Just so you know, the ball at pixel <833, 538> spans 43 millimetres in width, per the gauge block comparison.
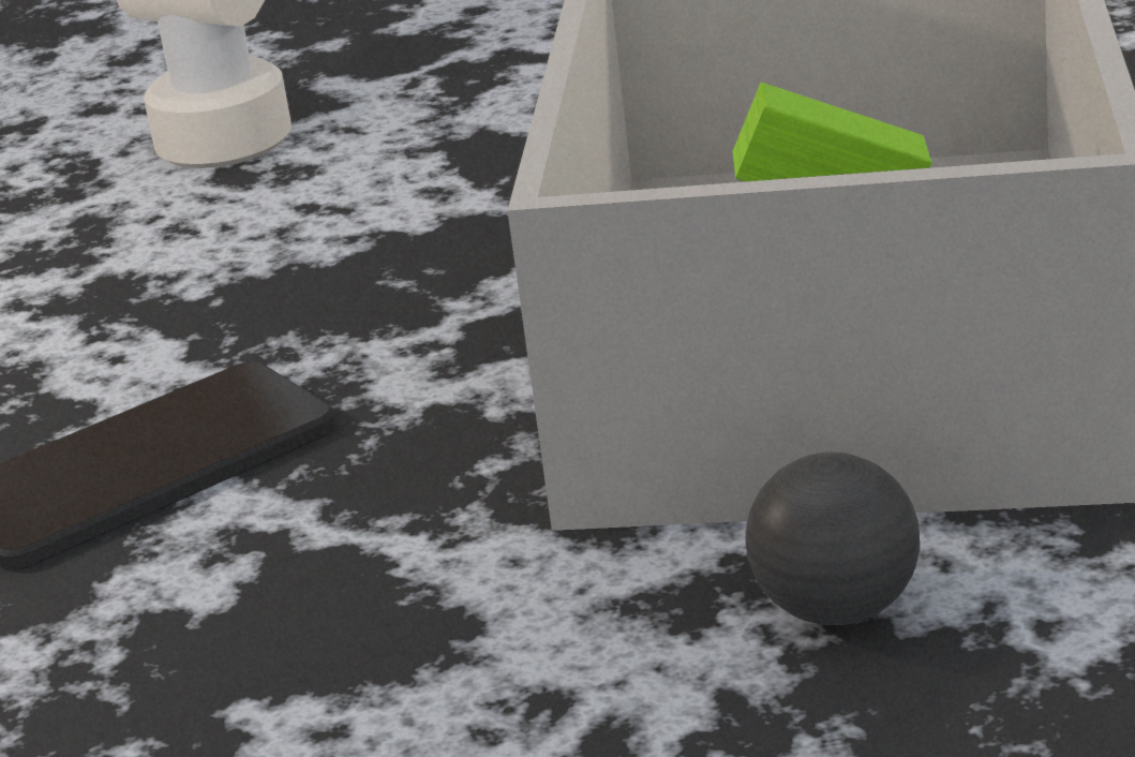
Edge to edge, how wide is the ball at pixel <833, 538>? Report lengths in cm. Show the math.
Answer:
Real size ~ 4.3 cm (from the question)
Answer: 4.3 cm
